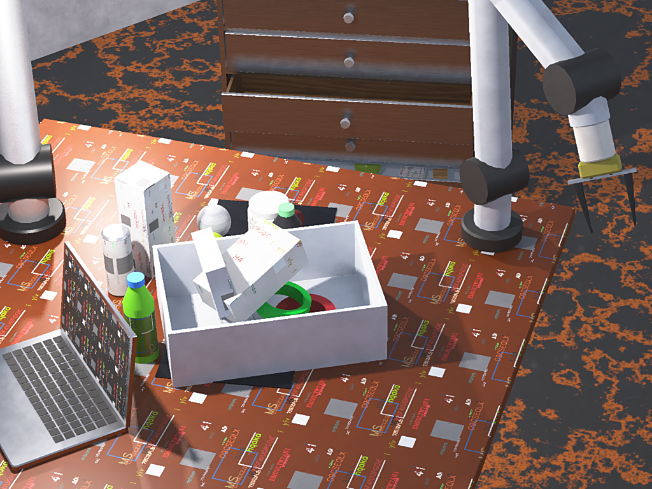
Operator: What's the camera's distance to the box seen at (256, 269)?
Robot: ~295 centimetres
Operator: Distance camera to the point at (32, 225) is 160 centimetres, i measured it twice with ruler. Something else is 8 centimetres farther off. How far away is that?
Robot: 168 centimetres
